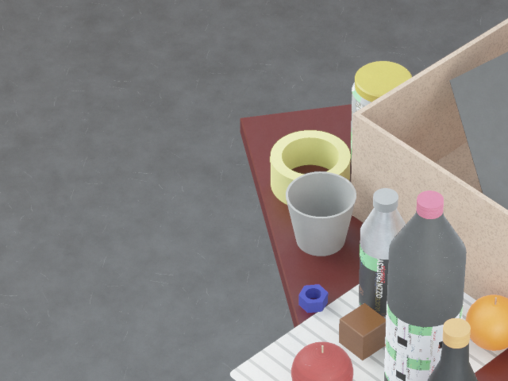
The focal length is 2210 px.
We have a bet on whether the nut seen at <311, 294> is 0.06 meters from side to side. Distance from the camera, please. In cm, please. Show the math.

True span ≈ 3.6 cm
Endpoints: (298, 298), (327, 298)
Span in pixels = 327 − 298 = 29 px
Distance = focal length × true span ÷ span in pixels = 2210 × 3.6 ÷ 29 = 274.3 cm
